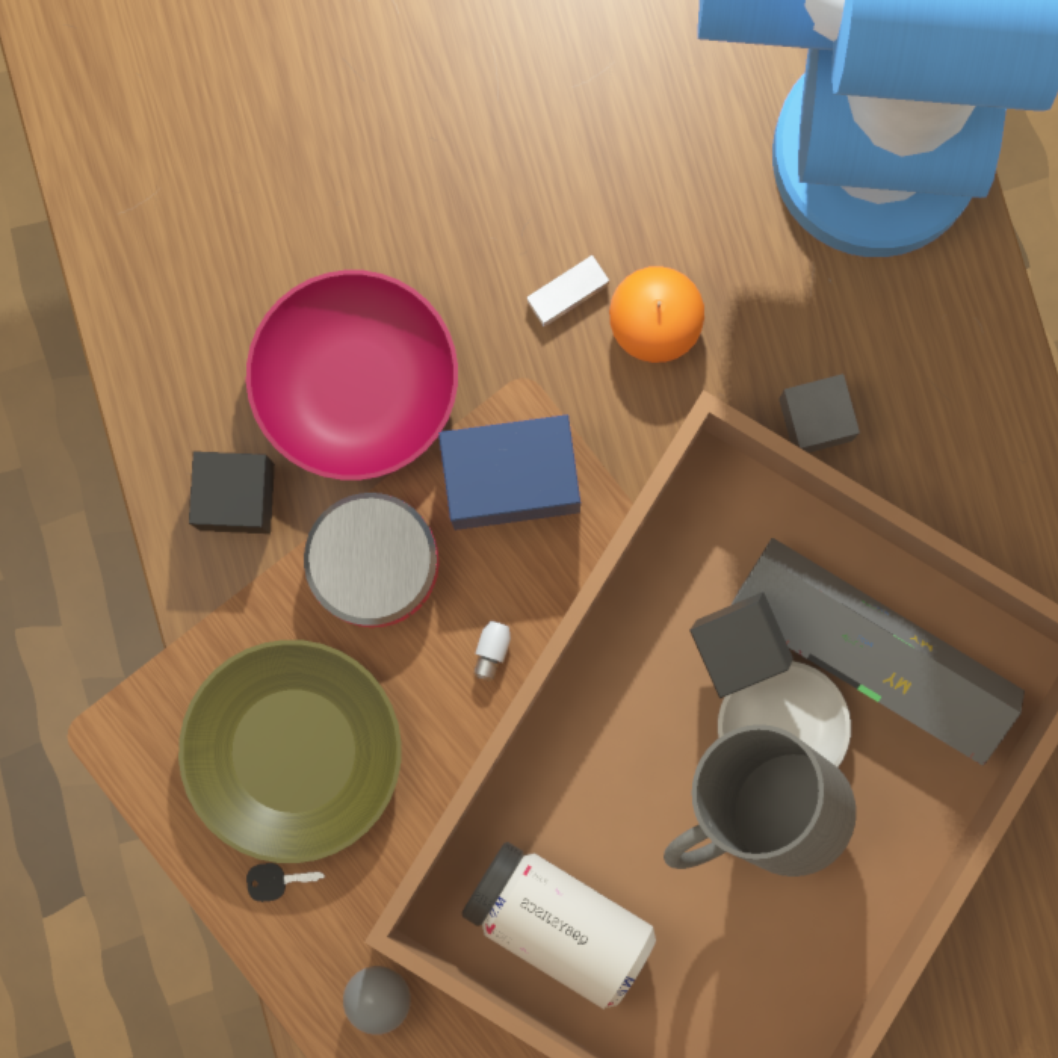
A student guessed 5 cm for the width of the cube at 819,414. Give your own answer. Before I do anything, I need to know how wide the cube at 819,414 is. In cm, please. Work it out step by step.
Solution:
Depth ≈ 149.9 cm
Opposite edges: (787, 423), (851, 406)
Size in the image = √((851 - 787)² + (423 - 406)²) = 66 px
Focal length ≈ 2350 px
True size = depth × size in the image / focal length = 149.9 × 66 / 2350 = 4.2 cm
